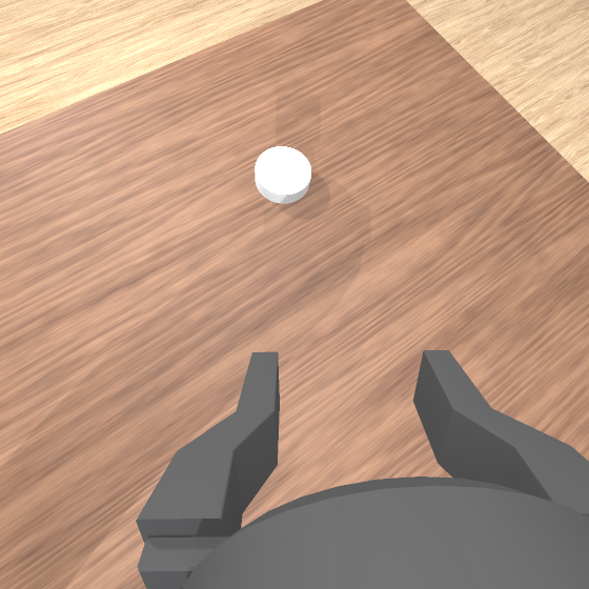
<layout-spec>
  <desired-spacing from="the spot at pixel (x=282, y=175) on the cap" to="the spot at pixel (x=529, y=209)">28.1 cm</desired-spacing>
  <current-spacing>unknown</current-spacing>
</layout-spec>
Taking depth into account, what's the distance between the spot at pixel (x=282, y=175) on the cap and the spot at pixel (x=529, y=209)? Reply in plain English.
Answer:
My estimate is 28.7 cm.
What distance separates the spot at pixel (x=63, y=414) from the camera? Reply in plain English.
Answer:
I'd say 30.6 cm.
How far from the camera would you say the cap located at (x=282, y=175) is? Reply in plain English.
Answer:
That's 37.9 cm.
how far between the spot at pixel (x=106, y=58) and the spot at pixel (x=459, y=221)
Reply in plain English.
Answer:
The distance is about 177.1 cm.
